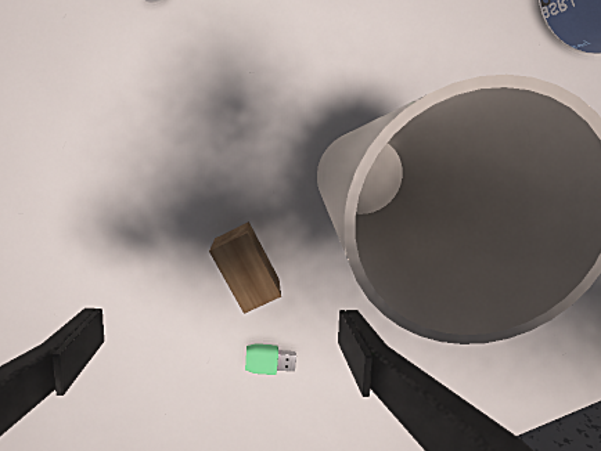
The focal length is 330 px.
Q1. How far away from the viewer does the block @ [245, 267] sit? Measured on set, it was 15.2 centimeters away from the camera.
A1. 15.2 centimeters

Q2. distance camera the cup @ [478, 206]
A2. 12.1 centimeters

